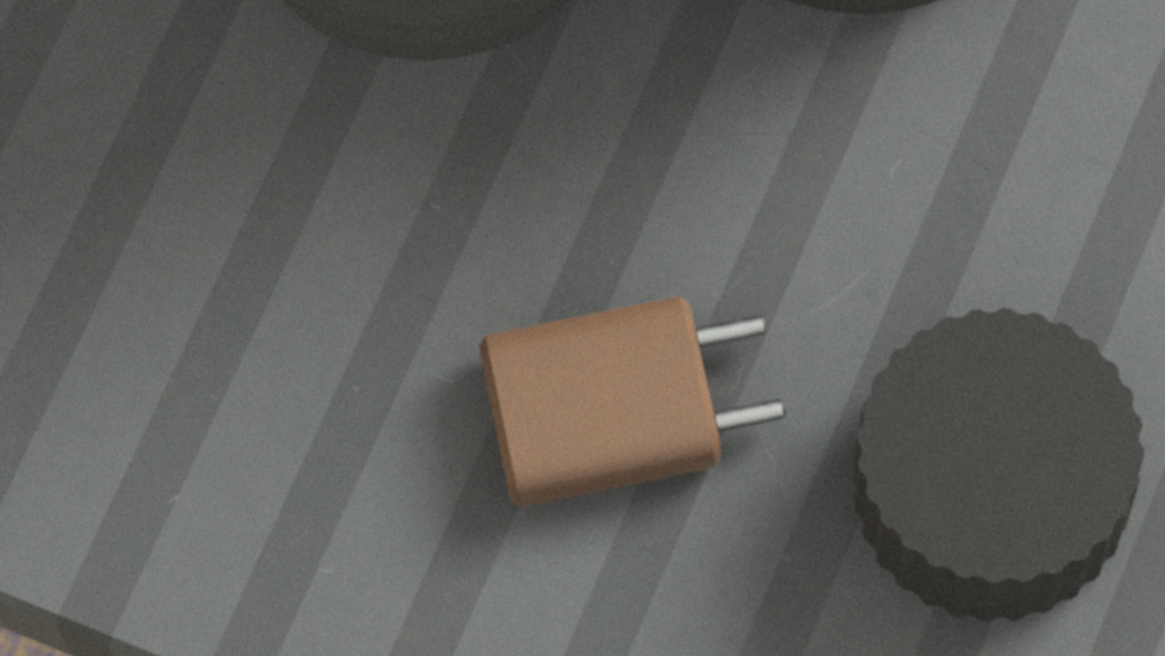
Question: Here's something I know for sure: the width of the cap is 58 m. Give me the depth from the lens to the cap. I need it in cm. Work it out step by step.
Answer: 58 m can't be right, so I'll go by the picture.
Real size ≈ 5.8 cm
Opposite edges: (857, 439), (1136, 490)
Size in pixels = √((1136 - 857)² + (490 - 439)²) = 284 px
Focal length ≈ 4580 px
Distance from the camera = focal length × real size / size in pixels = 4580 × 5.8 / 284 = 93.5 cm
